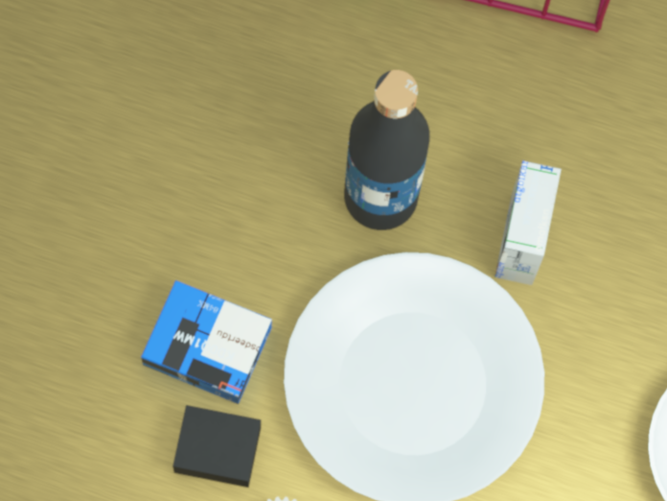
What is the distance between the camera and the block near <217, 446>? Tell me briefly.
The depth of the block near <217, 446> is 5.5 feet.
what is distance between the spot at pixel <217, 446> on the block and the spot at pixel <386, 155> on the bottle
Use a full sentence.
Measured point to point, the spot at pixel <217, 446> on the block and the spot at pixel <386, 155> on the bottle are 0.9 feet apart.
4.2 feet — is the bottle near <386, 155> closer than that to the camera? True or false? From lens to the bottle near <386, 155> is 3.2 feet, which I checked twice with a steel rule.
true
